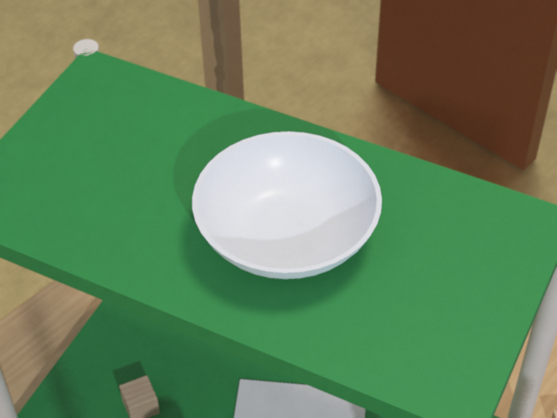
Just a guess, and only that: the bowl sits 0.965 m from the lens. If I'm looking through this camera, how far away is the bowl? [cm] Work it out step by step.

Actual span ≈ 11.7 cm
Edge pixels: (193, 205), (381, 205)
Span in pixels = 381 - 193 = 188 px
Focal length ≈ 1110 px
Distance = focal length * actual span / span in pixels = 1110 * 11.7 / 188 = 69.1 cm
